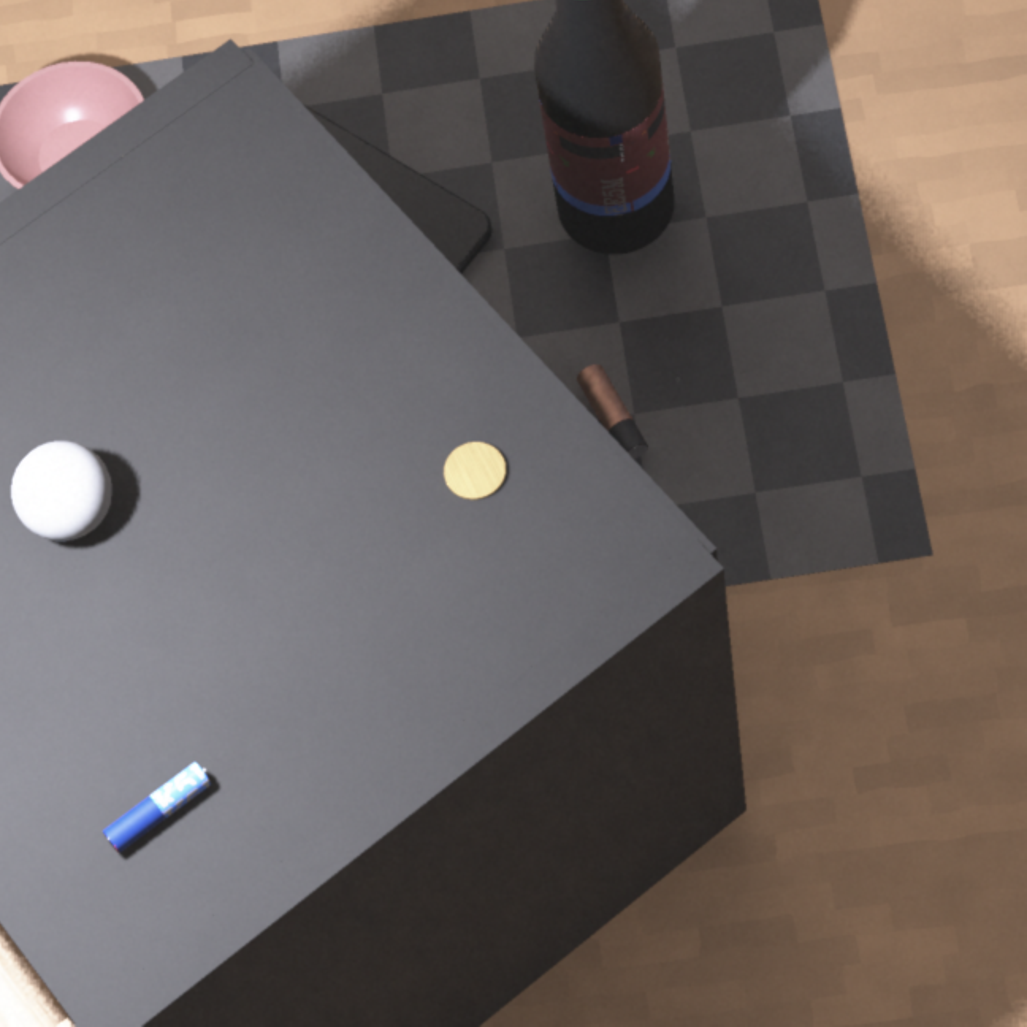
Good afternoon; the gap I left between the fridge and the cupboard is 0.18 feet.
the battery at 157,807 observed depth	4.3 feet
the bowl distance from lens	5.9 feet
